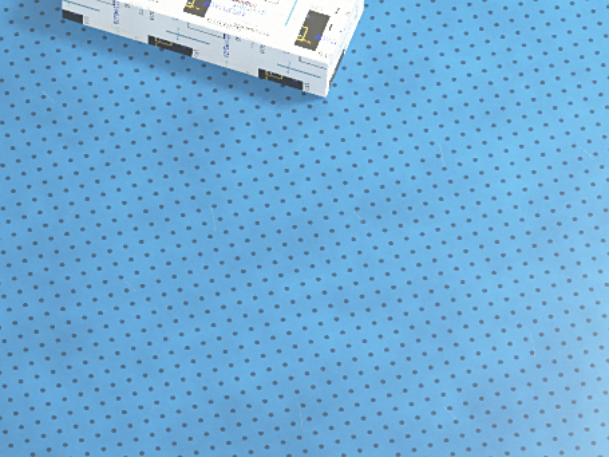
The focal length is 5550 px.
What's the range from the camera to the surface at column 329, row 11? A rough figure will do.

The depth is 4 m.

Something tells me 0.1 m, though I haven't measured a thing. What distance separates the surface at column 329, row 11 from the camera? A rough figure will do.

Roughly 4 m from the viewpoint.

